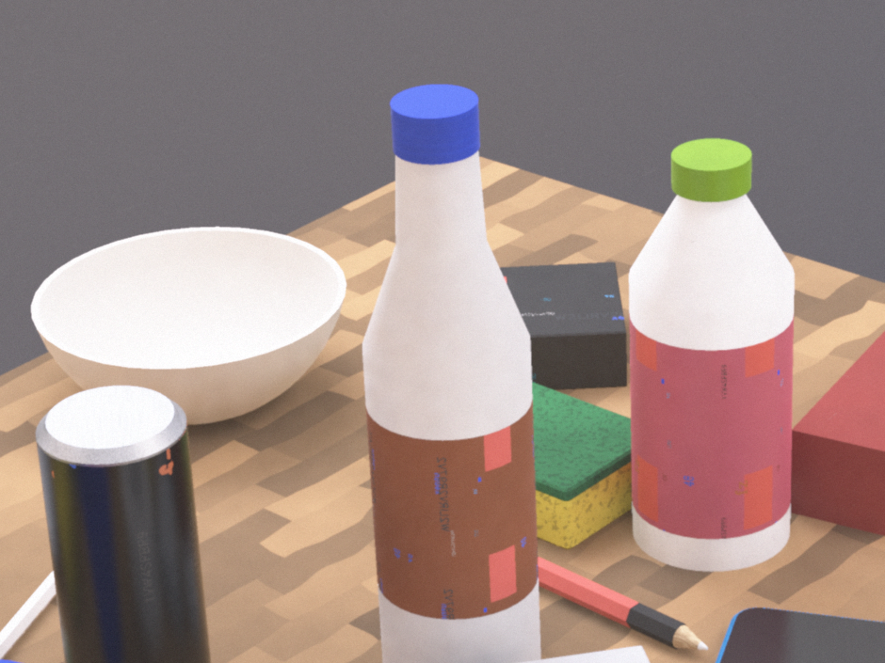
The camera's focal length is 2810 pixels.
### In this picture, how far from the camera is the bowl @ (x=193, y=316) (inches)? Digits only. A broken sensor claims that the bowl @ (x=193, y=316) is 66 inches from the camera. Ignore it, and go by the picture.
51.7

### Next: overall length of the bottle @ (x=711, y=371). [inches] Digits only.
6.8

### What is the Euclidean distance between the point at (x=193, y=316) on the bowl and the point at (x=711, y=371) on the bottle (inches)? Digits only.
12.6

